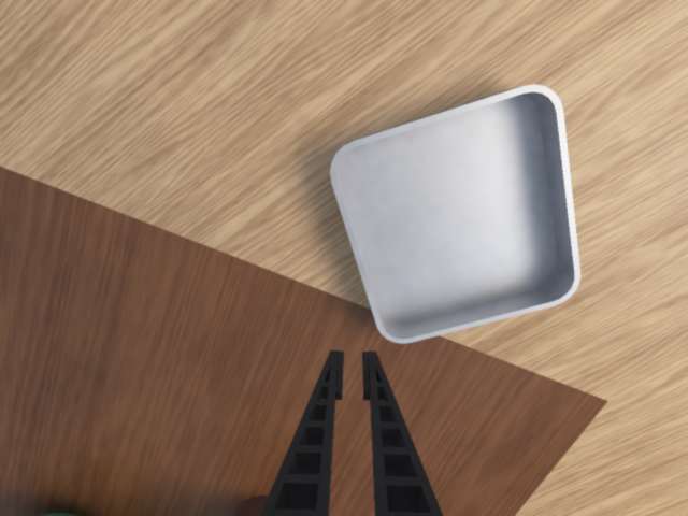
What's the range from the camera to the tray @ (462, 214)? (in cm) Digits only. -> 22.6
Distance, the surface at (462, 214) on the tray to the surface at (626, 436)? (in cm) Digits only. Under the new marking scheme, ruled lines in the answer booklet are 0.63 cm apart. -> 22.5
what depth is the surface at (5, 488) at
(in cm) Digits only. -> 31.1
